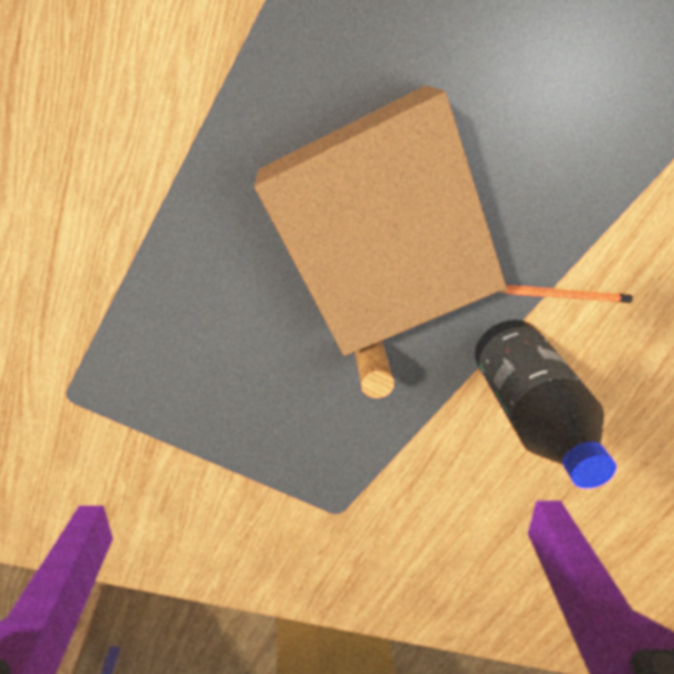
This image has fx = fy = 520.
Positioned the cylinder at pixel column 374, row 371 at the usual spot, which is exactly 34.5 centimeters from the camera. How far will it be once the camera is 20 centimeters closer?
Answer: That comes to 14.5 centimeters.
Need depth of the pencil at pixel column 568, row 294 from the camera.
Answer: The camera is 38.4 centimeters from the pencil at pixel column 568, row 294.
